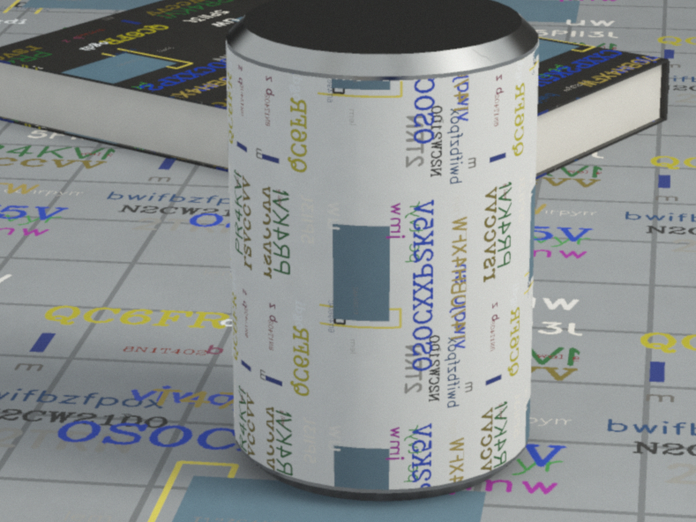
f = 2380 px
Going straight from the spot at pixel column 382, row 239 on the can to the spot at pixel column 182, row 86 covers 30.4 cm.
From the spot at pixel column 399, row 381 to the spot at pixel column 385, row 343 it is 1 cm.
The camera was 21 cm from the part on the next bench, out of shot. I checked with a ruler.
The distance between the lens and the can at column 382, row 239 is 54.2 cm.
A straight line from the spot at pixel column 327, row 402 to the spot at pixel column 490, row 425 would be 4.1 cm long.
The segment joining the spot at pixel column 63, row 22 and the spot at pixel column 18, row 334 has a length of 36.9 cm.
